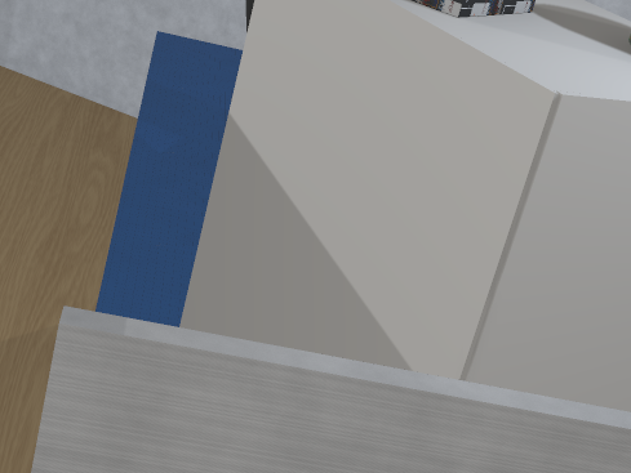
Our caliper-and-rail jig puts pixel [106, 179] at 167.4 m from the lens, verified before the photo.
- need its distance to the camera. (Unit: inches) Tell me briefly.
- 167.4 m can't be right. It looks like about 167.4 inches.
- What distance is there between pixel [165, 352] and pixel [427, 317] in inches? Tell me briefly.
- Just about 10.7 inches.
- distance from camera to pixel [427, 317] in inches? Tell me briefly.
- Around 33.4 inches.
